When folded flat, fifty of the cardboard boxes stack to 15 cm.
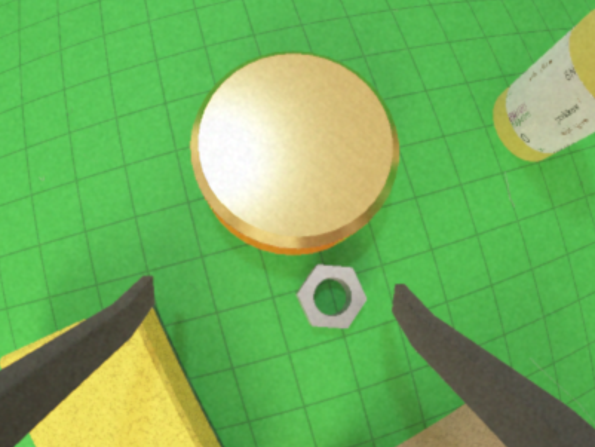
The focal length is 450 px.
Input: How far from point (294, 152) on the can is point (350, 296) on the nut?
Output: About 6.5 cm.
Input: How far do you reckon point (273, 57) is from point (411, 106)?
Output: It comes to 7.9 cm.
